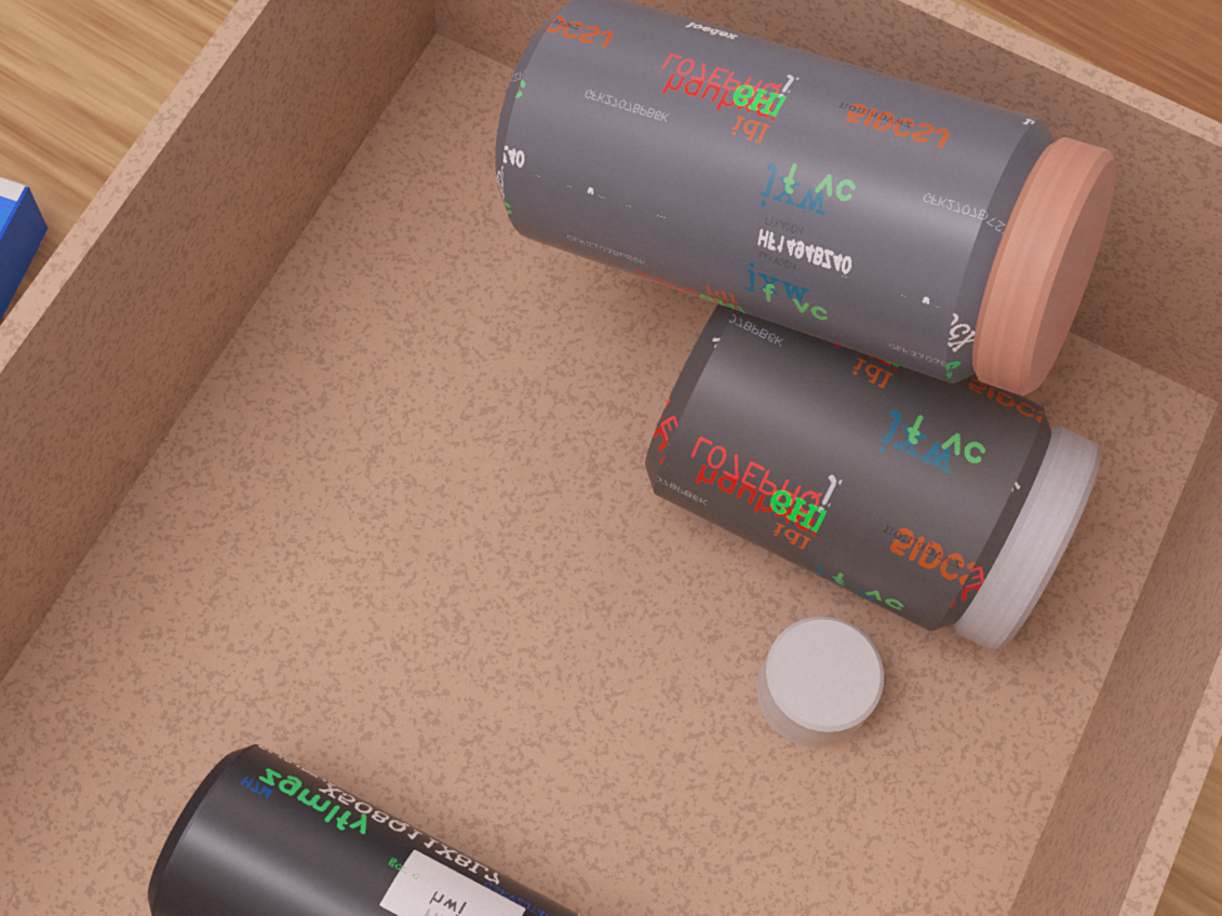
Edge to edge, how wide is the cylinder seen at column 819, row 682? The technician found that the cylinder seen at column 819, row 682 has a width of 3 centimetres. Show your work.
Actual size = 3.0 cm, as given
There's nothing to calculate: the width is 3.0 cm.
